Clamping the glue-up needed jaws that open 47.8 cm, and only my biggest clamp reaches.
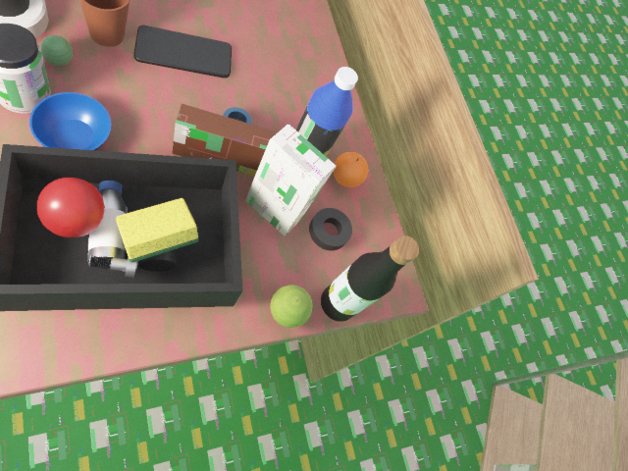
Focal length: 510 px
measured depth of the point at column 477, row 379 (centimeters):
183.7
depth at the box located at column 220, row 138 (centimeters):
74.9
